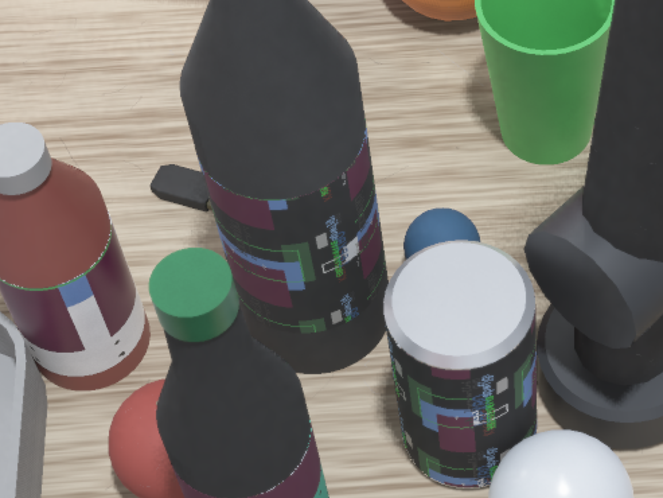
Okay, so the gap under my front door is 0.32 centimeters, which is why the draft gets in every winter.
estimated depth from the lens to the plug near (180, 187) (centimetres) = 93
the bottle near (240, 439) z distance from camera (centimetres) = 67
